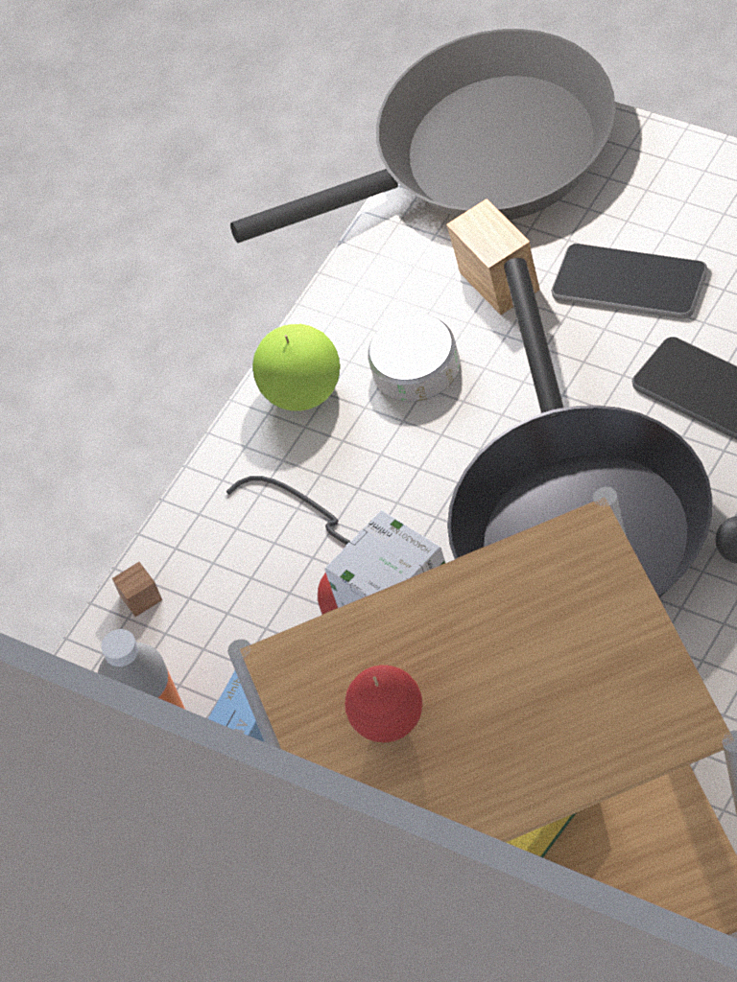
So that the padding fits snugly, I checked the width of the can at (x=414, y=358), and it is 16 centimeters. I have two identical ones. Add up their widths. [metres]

Going by the figure you gave, it's 0.32 m.

